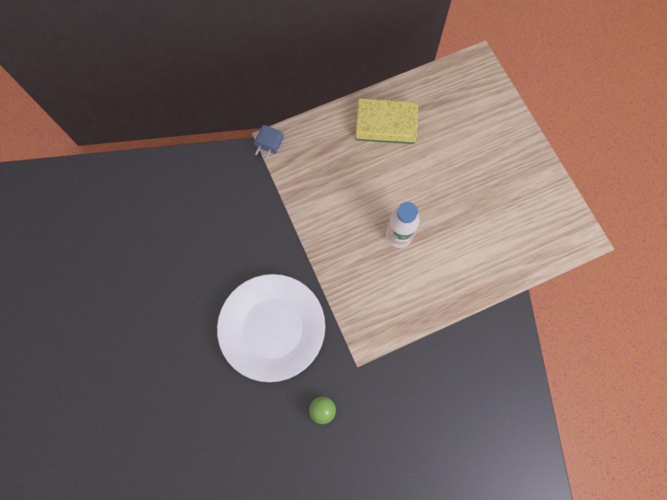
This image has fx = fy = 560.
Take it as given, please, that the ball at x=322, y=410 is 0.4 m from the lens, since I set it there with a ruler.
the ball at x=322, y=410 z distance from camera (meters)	0.4
